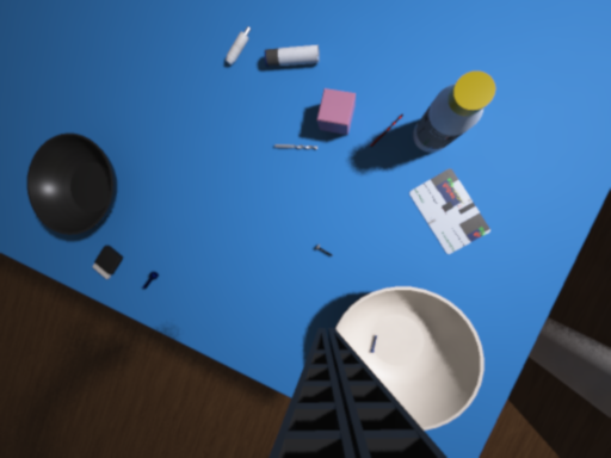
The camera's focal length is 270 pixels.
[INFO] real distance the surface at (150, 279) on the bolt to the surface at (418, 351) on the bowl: 356 millimeters
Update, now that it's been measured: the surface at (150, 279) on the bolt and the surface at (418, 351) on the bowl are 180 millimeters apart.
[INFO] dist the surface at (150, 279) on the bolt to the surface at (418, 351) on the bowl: 180 millimeters
